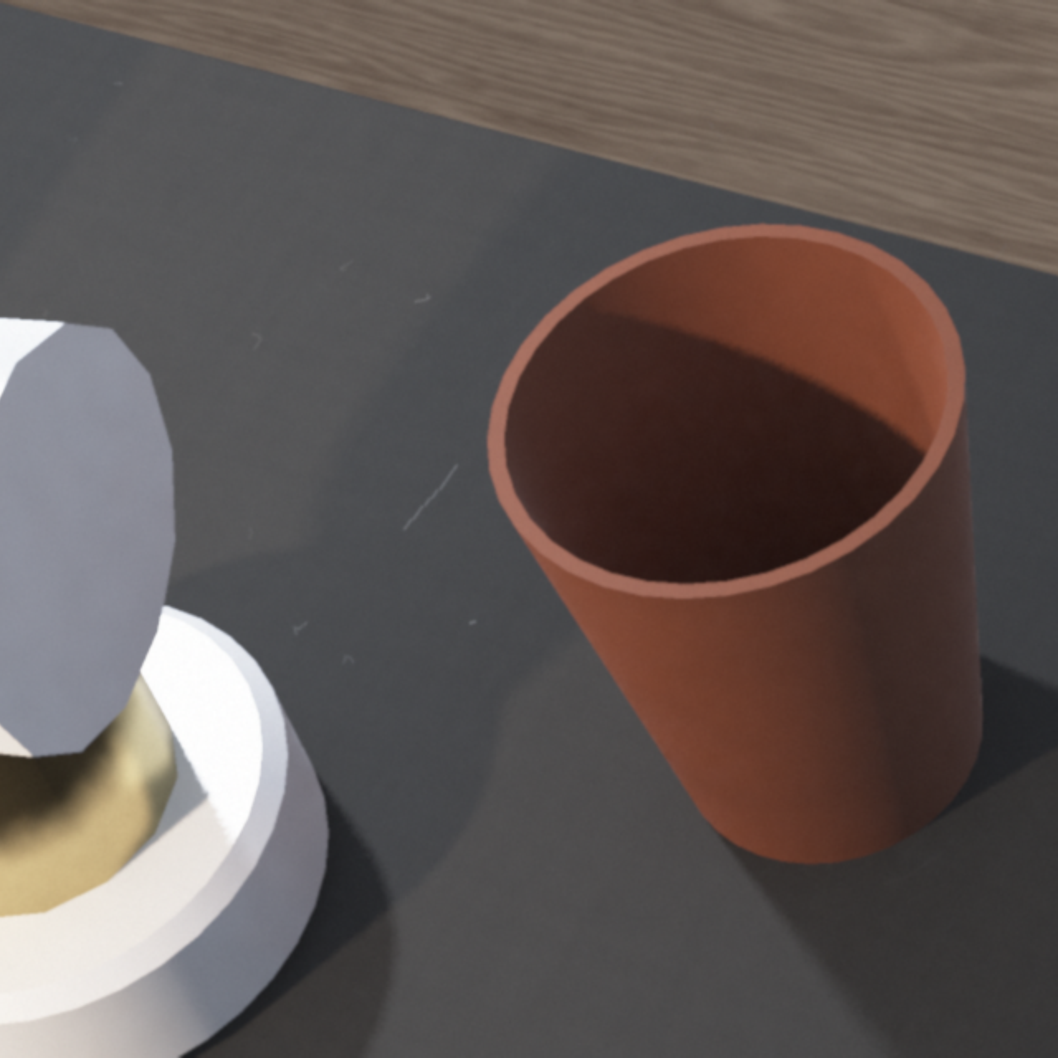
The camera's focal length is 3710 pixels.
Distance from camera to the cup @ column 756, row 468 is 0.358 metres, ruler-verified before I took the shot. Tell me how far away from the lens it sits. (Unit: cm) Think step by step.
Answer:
Distance from the camera = 35.8 cm, as given
No estimate is needed, so the answer is 35.8 cm.
